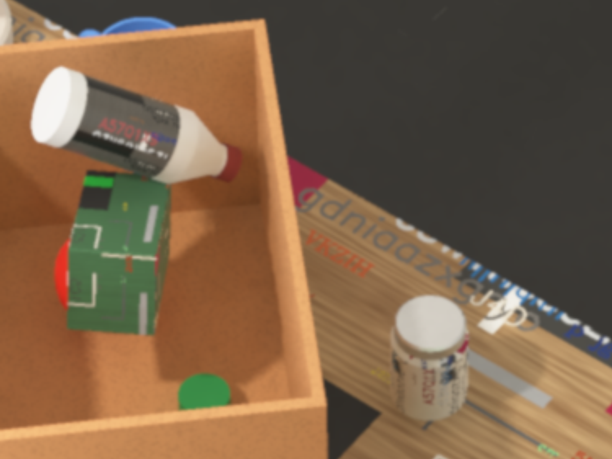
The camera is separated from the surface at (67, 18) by 4.19 meters.
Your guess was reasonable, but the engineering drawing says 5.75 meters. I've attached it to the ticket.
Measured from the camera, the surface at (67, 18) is 5.75 meters away.
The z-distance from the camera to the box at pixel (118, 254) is 3.73 meters.
